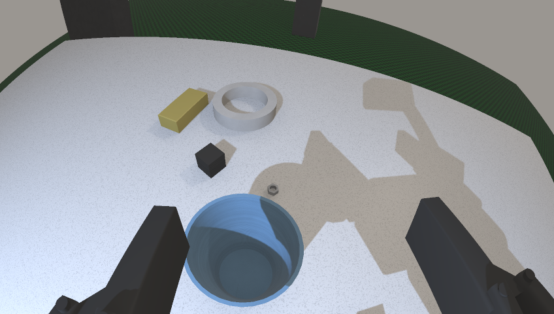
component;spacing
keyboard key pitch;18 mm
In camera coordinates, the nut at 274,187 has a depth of 304 mm.
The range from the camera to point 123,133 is 346 mm.
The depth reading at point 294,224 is 176 mm.
